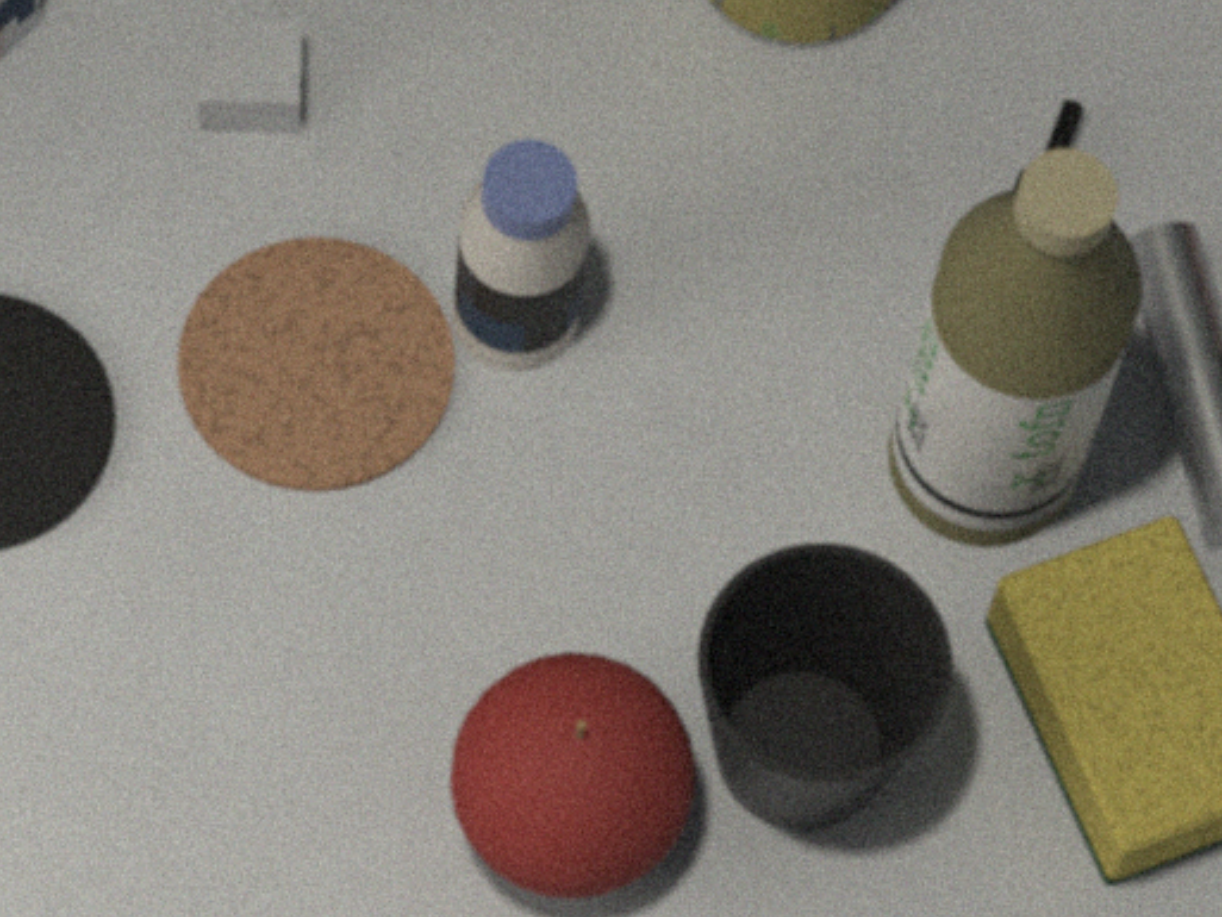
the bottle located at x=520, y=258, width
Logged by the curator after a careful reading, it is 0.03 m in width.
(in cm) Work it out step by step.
Actual size ≈ 3.0 cm (your figure)
So the width is 3.0 cm.
